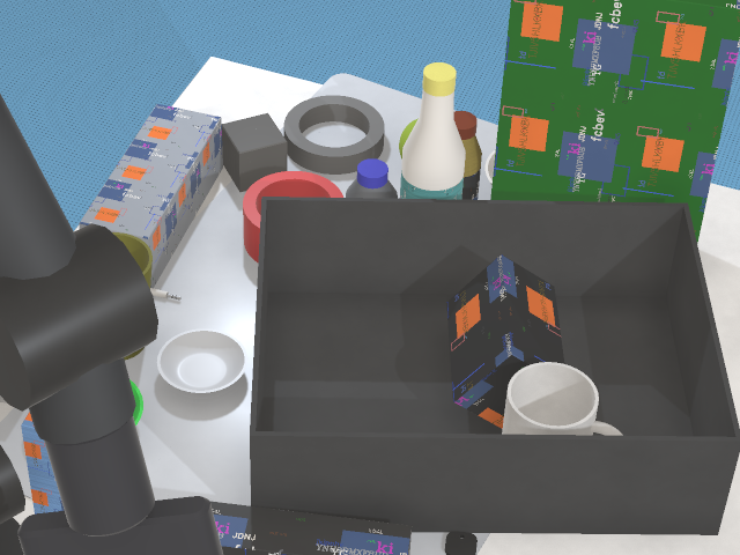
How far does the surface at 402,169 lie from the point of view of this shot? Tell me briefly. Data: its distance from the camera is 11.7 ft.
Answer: The distance from the camera to the surface at 402,169 is 11.7 ft.
